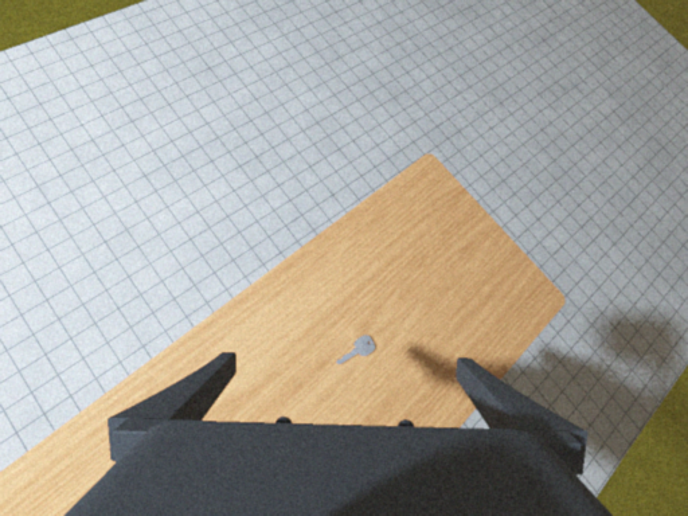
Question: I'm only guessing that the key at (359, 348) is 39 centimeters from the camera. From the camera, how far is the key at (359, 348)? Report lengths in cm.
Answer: Approximately 30 cm.

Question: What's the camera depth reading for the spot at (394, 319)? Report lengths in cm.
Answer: About 31.6 cm from the camera.

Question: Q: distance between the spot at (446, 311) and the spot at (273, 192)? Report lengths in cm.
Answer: Just about 24.8 cm.

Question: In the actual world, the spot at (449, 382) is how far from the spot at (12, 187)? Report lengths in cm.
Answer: Around 51.1 cm, point to point.

